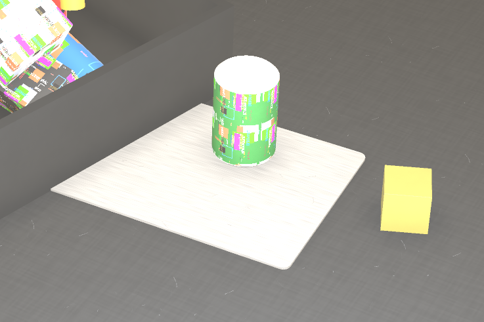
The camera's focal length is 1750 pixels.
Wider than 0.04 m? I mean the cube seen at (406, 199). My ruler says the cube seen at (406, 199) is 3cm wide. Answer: No.
